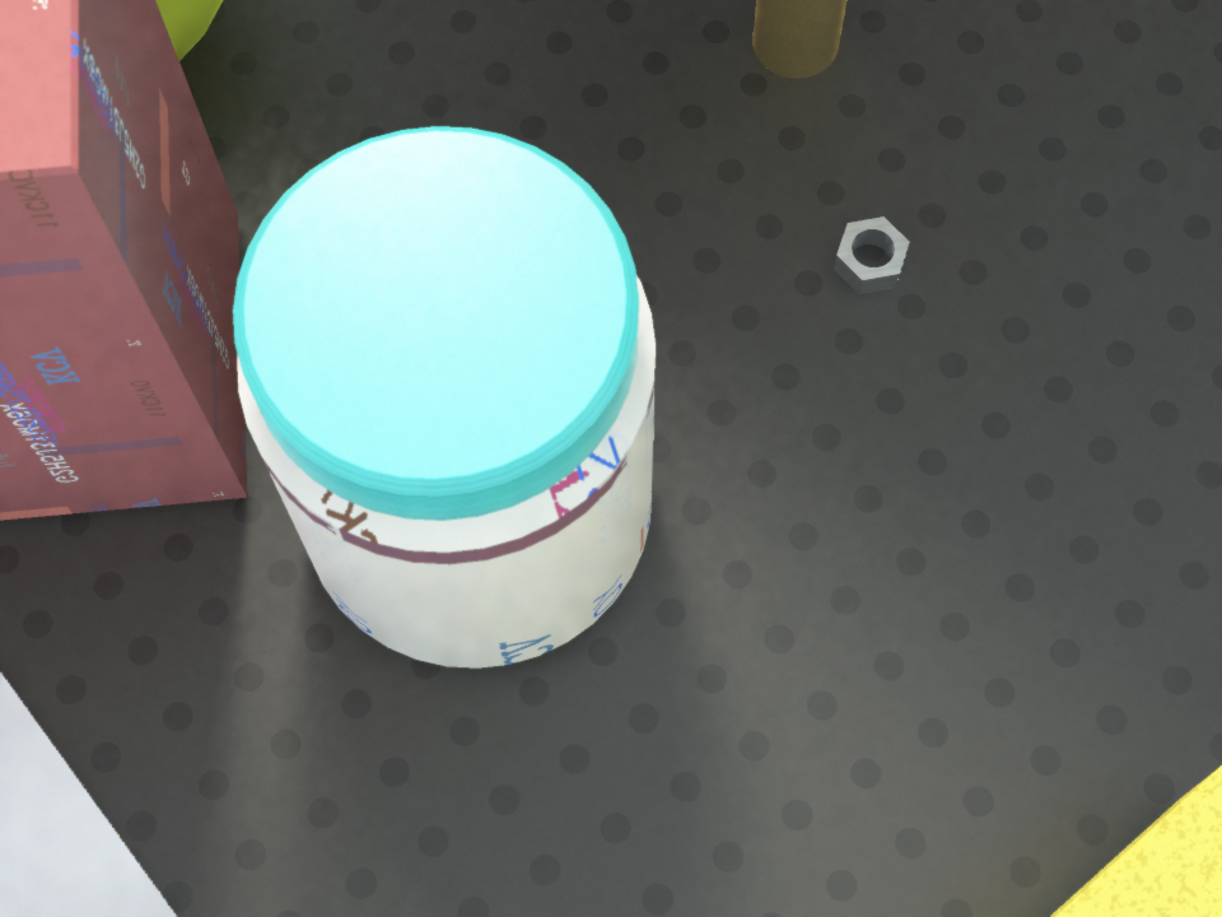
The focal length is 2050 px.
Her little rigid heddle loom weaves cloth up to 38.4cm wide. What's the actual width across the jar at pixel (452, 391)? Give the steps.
Distance ≈ 32.1 cm
Opposite edges: (244, 415), (653, 380)
Size in pixels = √((653 − 244)² + (415 − 380)²) = 410 px
True size = distance × size in pixels ÷ focal length = 32.1 × 410 ÷ 2050 = 6.4 cm
